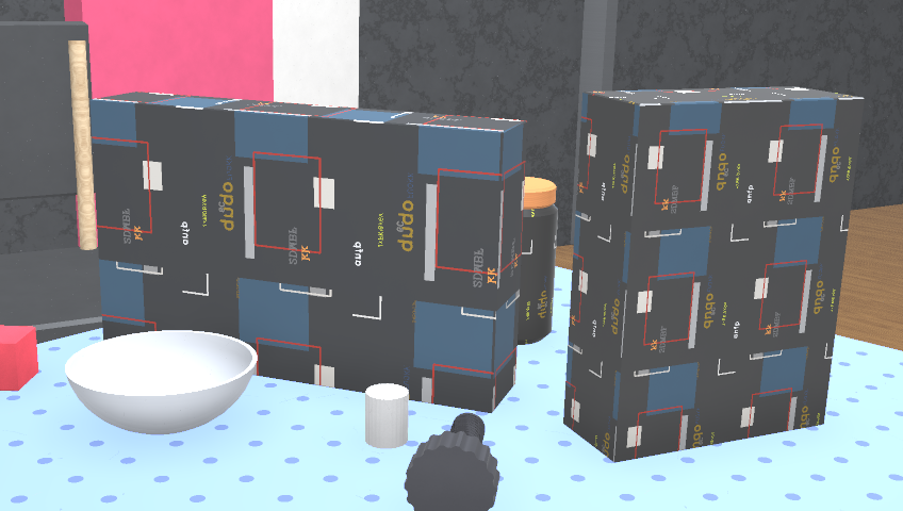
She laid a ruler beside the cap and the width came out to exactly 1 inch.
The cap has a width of 1 inch.
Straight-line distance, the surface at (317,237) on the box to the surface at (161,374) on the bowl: 6 inches.
